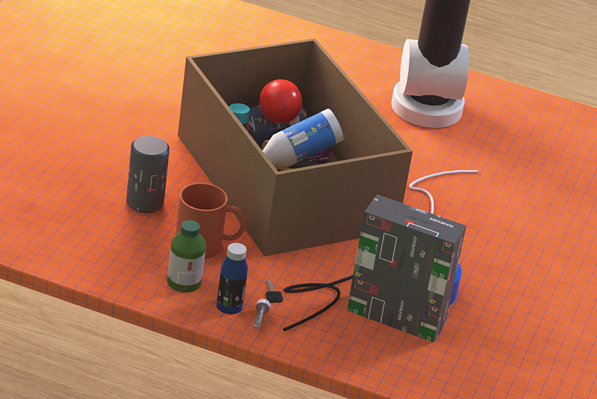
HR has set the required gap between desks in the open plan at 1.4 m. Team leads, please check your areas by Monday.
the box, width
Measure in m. 0.16 m.
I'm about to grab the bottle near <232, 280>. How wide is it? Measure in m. 0.04 m.
